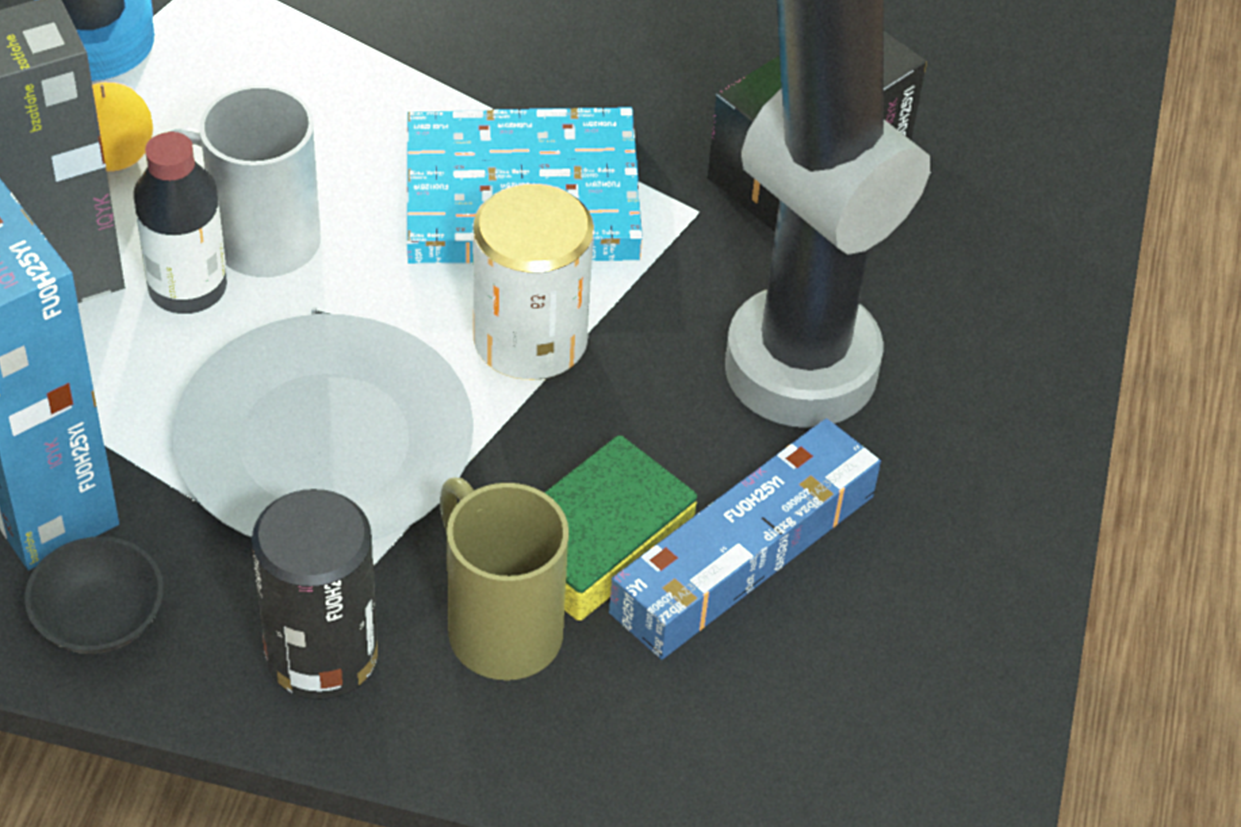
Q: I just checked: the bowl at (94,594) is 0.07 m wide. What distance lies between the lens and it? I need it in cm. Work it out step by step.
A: True size = 7.0 cm (your figure)
Edge pixels: (48, 639), (139, 548)
Size in pixels = sqrt((139 - 48)^2 + (639 - 548)^2) = 129 px
Focal length ≈ 2440 px
Distance from the camera = focal length * true size / size in pixels = 2440 * 7.0 / 129 = 132.4 cm
